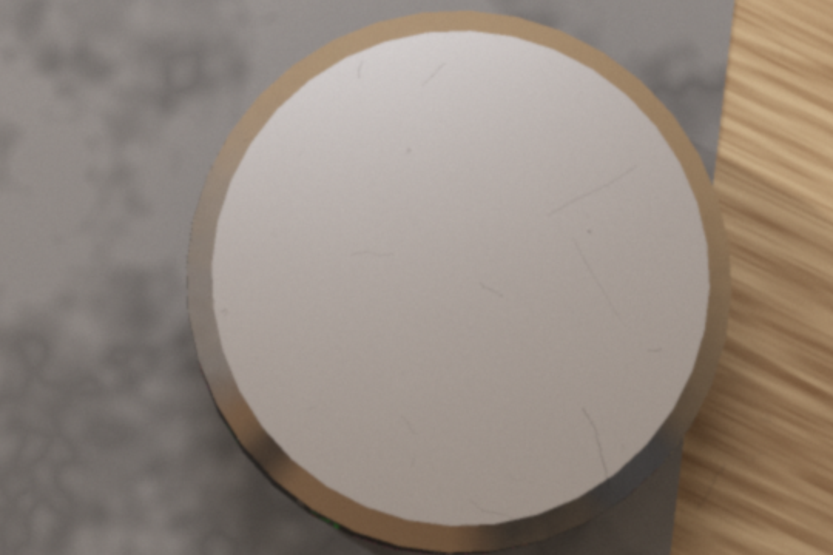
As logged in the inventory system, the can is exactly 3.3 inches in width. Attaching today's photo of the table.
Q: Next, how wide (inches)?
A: 3.3 inches
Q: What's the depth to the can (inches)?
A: 19 inches
